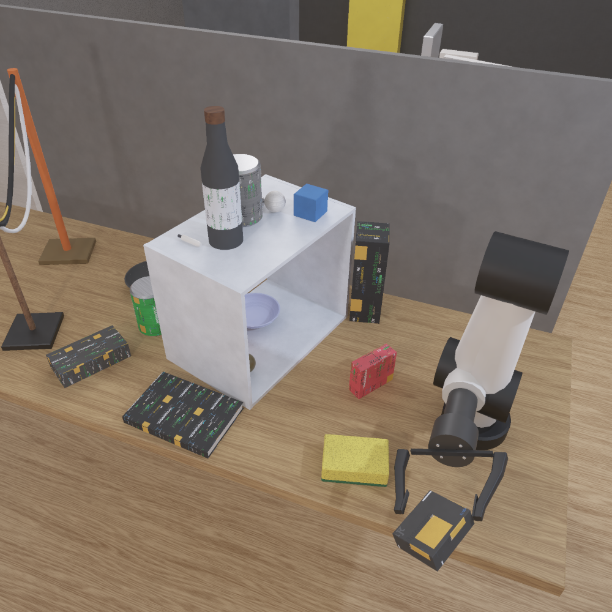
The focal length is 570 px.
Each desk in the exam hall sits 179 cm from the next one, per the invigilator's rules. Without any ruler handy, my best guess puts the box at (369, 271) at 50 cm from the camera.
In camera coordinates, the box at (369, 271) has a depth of 116 cm.
